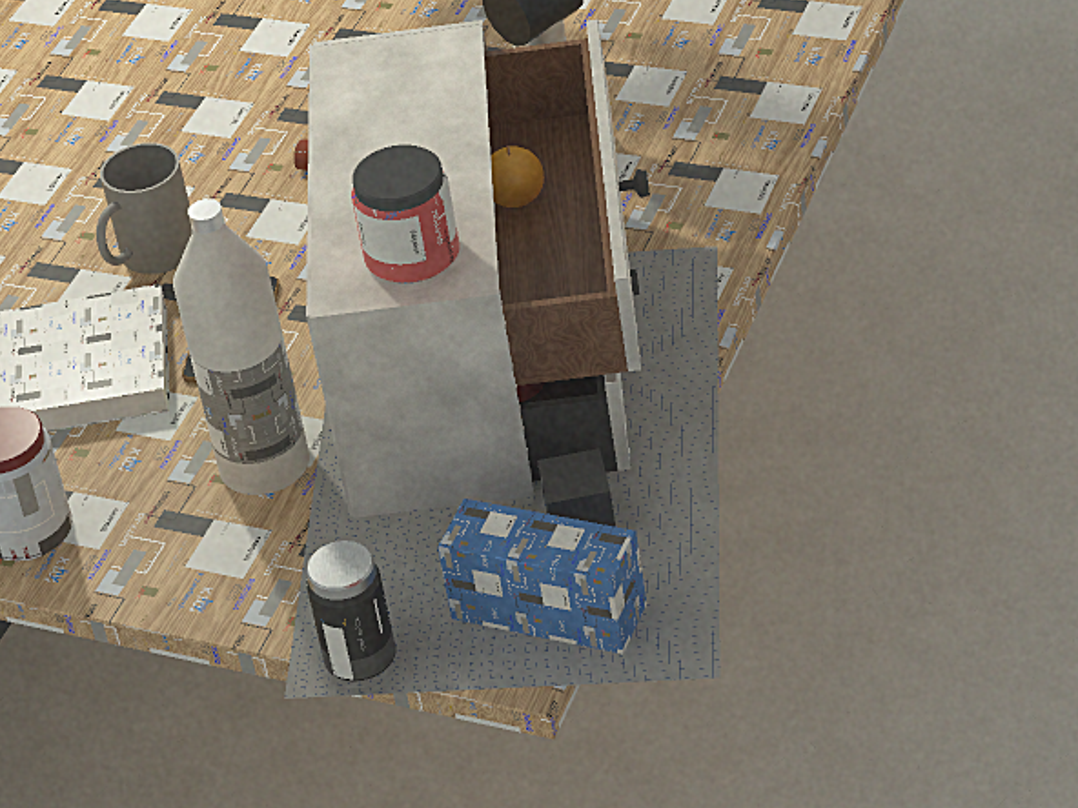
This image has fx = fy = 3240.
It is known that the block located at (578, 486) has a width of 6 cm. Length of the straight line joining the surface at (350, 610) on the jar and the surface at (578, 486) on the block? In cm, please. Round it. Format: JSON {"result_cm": 27}
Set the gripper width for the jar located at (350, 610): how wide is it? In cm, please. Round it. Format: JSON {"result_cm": 7}
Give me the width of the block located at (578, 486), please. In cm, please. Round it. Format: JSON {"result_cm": 6}
